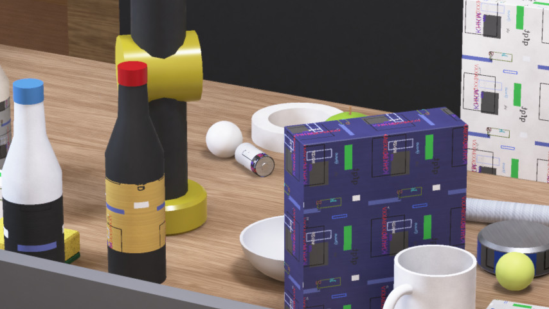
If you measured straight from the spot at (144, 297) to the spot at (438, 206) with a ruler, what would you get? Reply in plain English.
Estimated: 0.49 m.
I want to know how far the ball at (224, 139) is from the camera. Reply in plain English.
Its depth is about 2.87 m.
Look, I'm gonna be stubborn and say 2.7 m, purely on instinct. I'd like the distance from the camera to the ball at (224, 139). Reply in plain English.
It's 2.87 m away.
